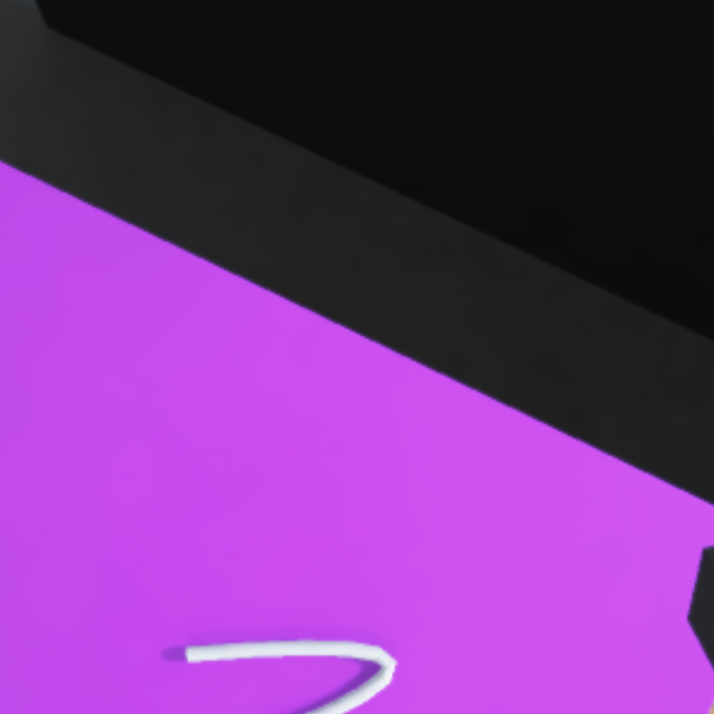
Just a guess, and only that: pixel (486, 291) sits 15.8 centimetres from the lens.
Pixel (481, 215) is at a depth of 110.8 centimetres.
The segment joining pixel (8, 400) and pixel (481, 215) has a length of 78.9 centimetres.
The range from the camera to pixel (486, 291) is 115.1 centimetres.
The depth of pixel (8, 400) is 39.2 centimetres.
